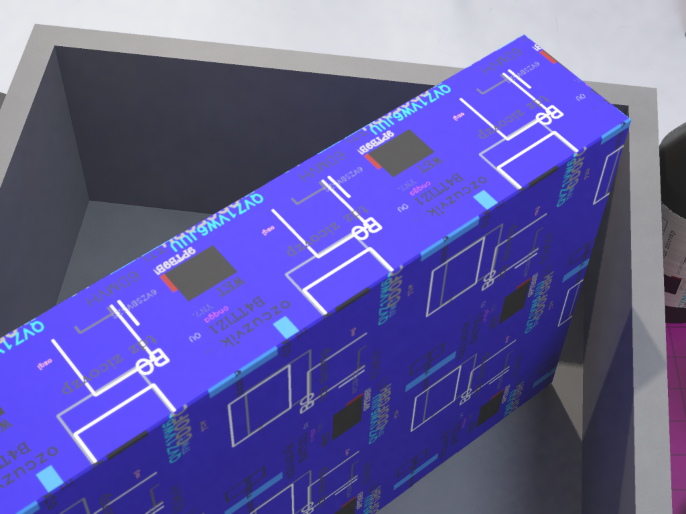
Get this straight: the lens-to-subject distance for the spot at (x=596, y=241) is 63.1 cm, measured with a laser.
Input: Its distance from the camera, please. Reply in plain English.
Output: The depth is 63.1 cm.
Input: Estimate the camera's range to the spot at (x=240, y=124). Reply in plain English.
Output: It's 62.1 cm away.
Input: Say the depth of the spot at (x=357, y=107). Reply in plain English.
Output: 60.1 cm from the camera.
